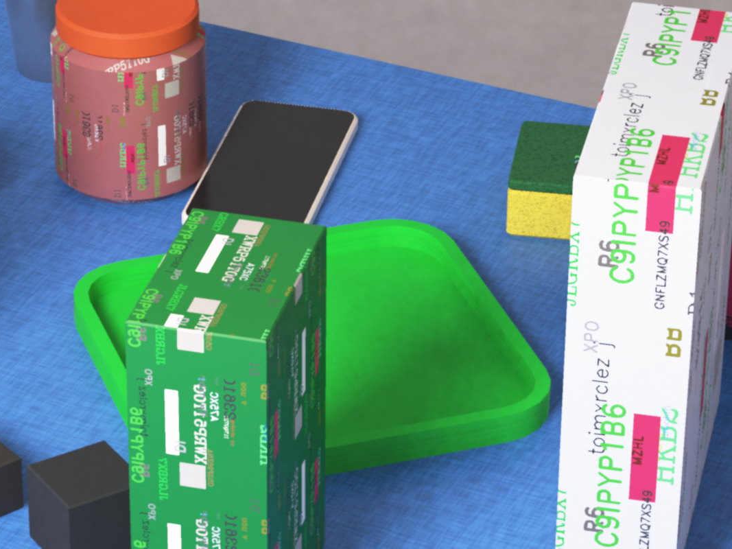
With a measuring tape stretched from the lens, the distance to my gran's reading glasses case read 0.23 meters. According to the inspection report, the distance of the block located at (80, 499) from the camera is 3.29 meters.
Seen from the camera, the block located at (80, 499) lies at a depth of 3.29 meters.
